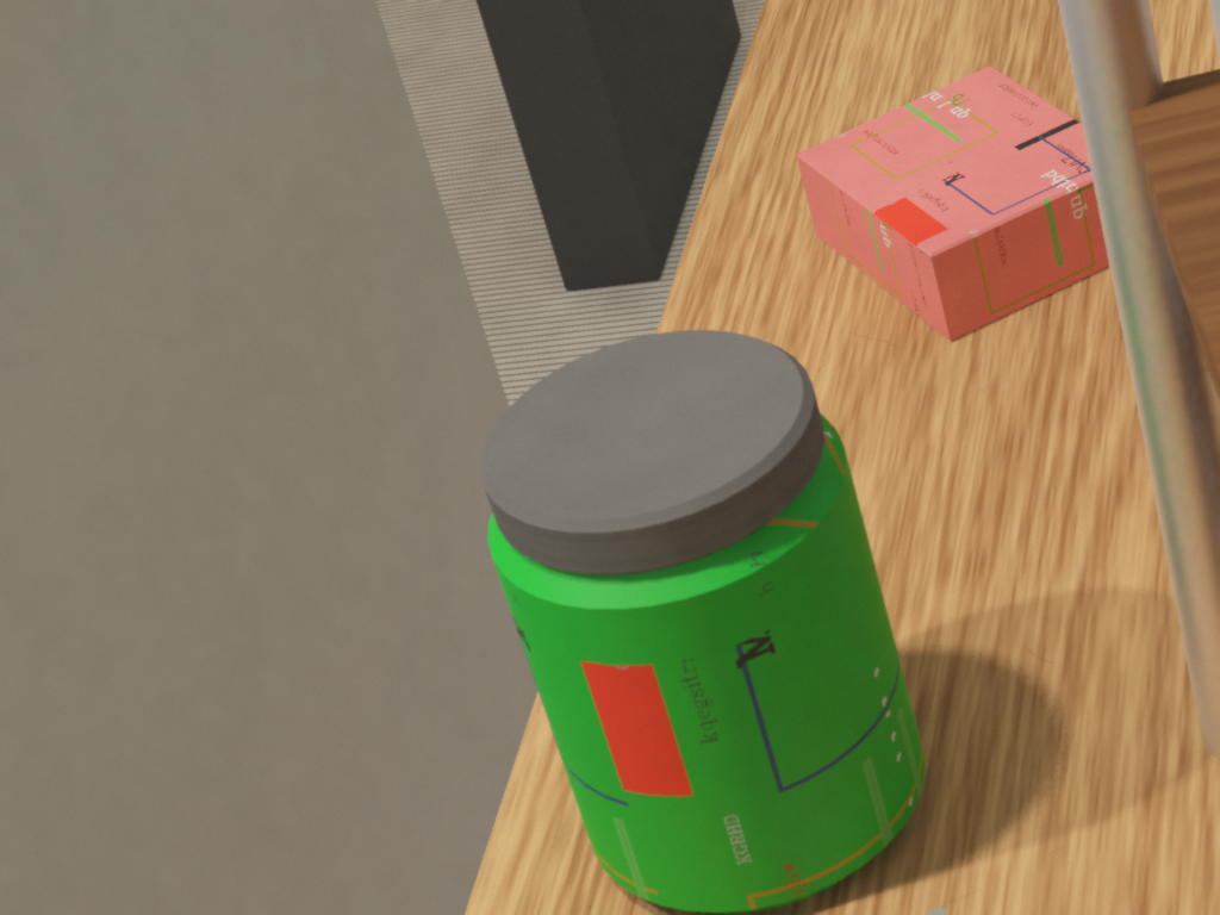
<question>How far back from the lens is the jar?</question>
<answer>0.654 m</answer>
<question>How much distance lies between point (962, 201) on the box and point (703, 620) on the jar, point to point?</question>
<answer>0.271 m</answer>
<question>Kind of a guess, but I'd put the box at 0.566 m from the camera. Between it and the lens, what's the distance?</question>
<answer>0.888 m</answer>
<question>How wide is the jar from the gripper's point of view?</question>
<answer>0.081 m</answer>
